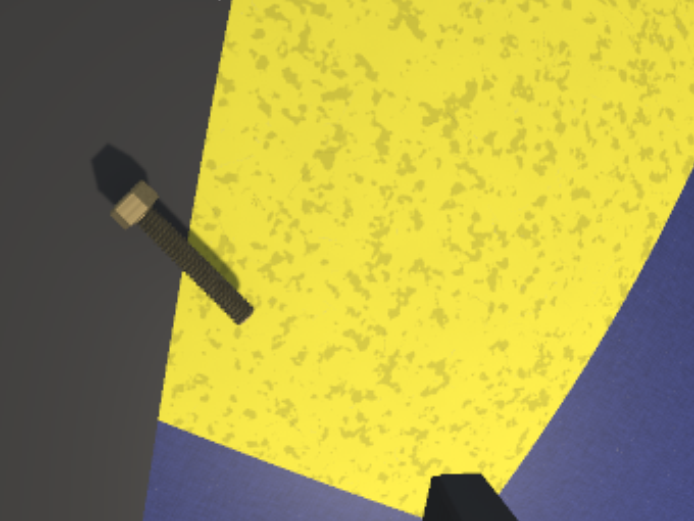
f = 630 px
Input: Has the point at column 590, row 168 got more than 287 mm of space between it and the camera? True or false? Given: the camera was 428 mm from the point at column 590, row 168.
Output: True
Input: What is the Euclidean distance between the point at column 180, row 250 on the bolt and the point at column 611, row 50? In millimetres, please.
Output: Approximately 324 mm
